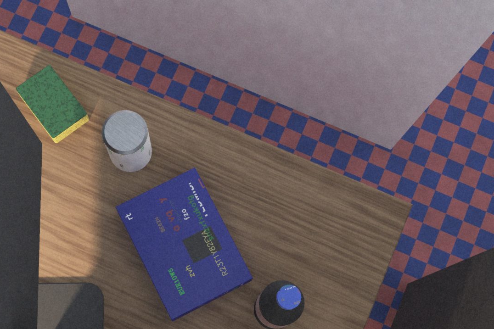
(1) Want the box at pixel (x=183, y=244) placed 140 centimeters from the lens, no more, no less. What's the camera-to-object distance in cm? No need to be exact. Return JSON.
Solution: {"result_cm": 131}
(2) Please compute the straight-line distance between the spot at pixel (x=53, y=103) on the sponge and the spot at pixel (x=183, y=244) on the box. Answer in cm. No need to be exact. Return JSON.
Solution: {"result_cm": 30}
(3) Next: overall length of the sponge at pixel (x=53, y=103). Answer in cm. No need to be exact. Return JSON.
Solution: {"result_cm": 11}
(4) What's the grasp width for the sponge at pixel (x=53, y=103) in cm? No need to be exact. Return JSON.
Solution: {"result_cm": 7}
